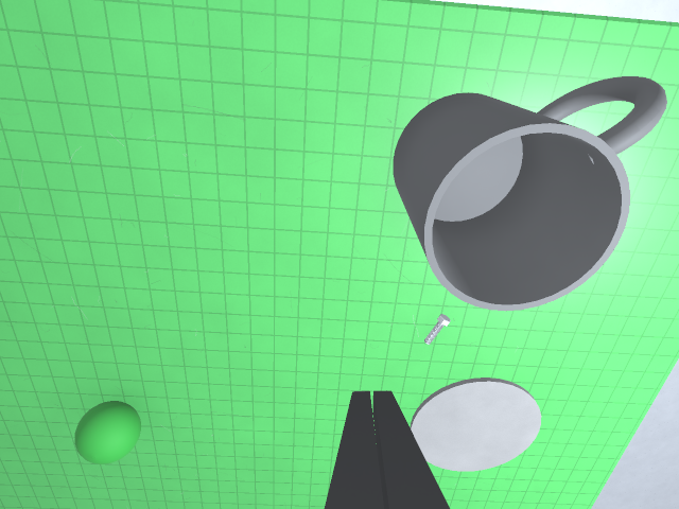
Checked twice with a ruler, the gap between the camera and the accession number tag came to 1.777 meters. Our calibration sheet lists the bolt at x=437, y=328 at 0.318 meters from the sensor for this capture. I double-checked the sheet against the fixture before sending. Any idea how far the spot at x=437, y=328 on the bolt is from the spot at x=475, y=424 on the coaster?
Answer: 0.119 meters.
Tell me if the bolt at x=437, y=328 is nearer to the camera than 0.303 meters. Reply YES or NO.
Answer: NO.
